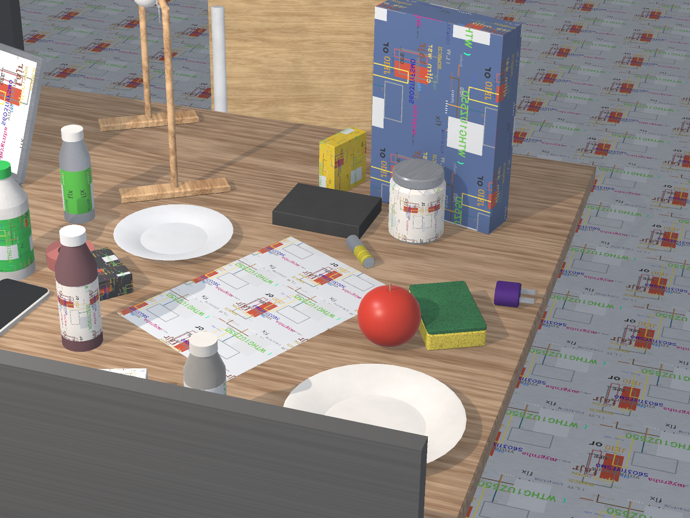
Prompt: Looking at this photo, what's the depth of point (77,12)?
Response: 531cm

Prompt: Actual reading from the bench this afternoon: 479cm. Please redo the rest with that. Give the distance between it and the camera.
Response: 479cm

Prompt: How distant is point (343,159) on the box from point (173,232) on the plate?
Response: 25cm

